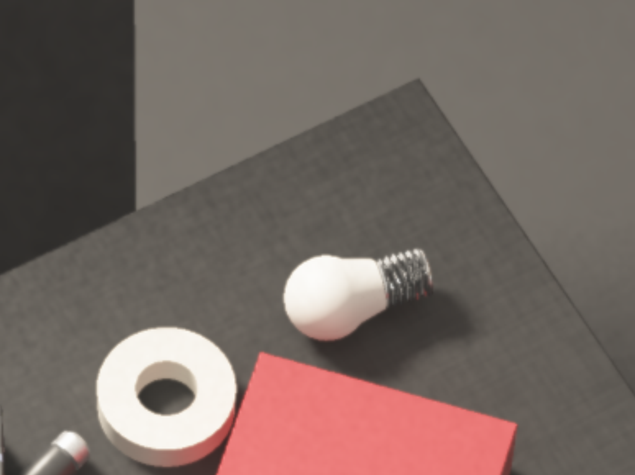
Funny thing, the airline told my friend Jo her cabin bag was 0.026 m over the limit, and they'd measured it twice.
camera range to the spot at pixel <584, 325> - 2.34 m
